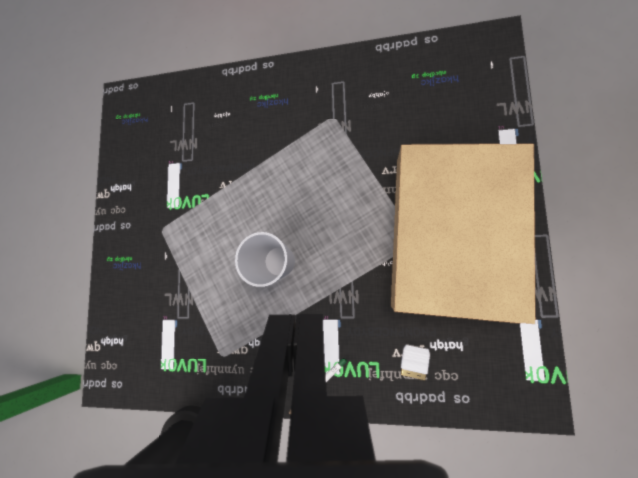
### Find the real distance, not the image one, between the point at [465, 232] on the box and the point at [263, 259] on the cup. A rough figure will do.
about 0.3m

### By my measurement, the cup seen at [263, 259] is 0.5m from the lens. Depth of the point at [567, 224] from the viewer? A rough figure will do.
about 1.2m

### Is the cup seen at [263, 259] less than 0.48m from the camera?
no

